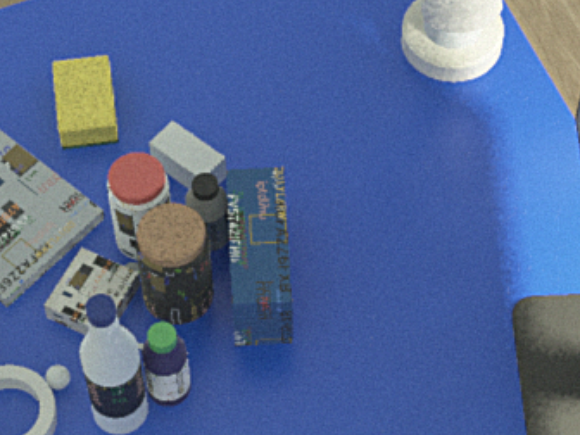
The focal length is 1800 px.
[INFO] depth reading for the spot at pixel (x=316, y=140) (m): 2.16
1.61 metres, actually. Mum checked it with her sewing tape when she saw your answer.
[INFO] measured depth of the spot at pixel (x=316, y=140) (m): 1.61
